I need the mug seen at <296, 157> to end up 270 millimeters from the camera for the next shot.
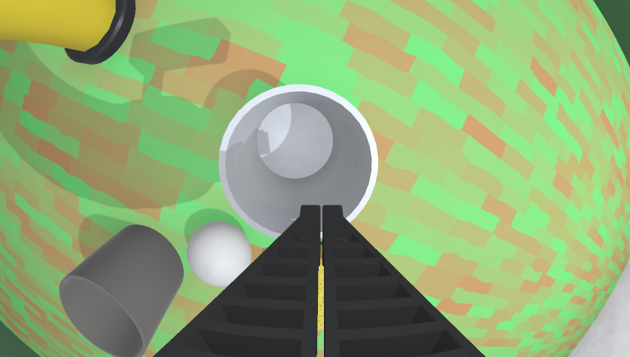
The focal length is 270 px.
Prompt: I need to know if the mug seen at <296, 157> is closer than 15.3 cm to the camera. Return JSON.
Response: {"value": false}

